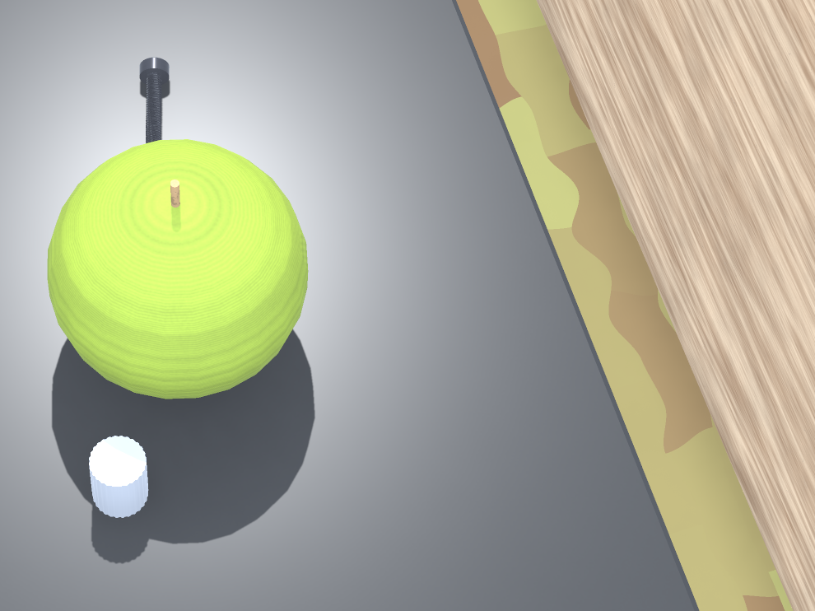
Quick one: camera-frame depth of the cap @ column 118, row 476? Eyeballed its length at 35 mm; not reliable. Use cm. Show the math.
Actual size: about 2.4 cm
Edges: (115, 435), (121, 517)
Size in the image = sqrt((121 - 115)^2 + (517 - 435)^2) = 82 px
Focal length: about 2430 px
Depth = focal length * actual size / size in the image = 2430 * 2.4 / 82 = 71.1 cm
